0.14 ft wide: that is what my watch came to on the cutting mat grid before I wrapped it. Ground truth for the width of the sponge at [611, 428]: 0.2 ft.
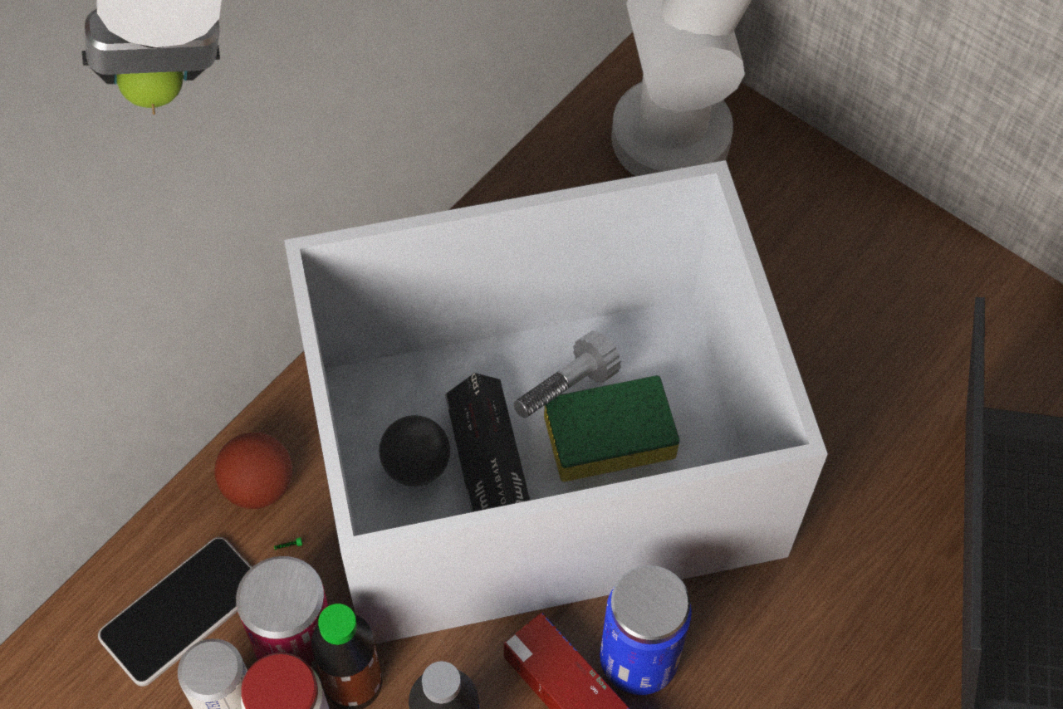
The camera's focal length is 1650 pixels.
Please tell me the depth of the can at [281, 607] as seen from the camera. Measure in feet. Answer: About 3.4 ft
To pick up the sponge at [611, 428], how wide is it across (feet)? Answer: 0.2 ft
